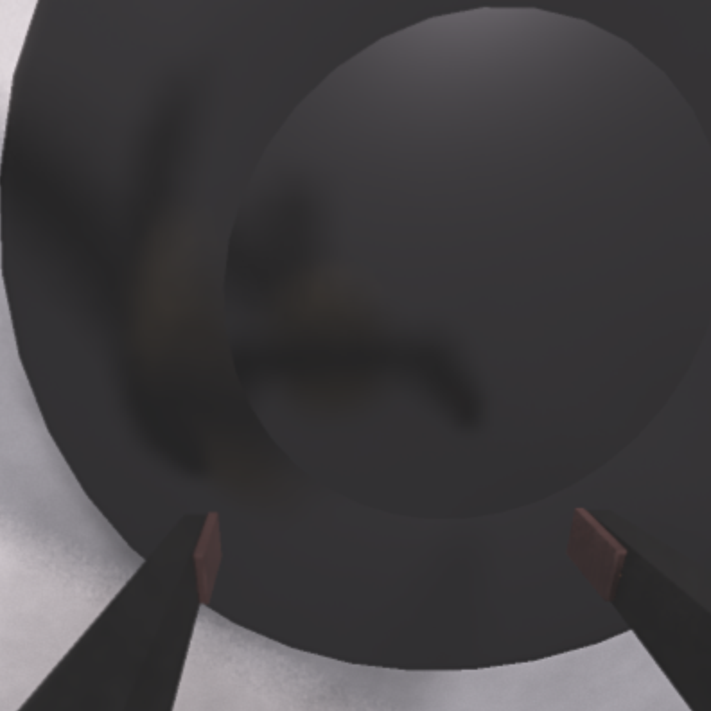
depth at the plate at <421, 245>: 13.5 cm
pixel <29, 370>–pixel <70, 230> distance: 3.9 cm
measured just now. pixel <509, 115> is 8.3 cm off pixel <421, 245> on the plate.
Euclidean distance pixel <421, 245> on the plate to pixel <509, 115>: 8.3 cm
